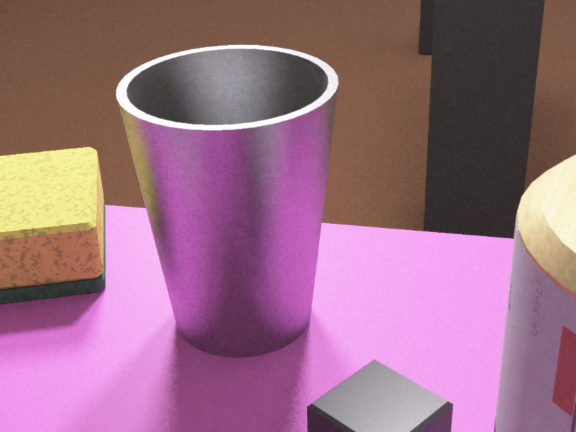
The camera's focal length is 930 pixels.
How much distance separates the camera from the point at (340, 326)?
The depth is 12.9 inches.
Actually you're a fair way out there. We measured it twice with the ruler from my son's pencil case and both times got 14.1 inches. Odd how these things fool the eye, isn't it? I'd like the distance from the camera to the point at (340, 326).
It's 14.1 inches away.
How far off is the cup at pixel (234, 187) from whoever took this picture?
It's 11.7 inches away.
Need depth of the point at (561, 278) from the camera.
6.9 inches from the camera.
